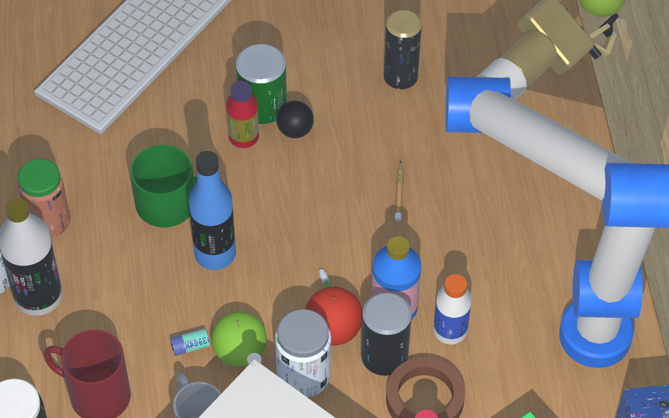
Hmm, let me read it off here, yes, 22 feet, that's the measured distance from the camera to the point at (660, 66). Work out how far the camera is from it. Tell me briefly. Seen from the camera, the point at (660, 66) lies at a depth of 22 feet.
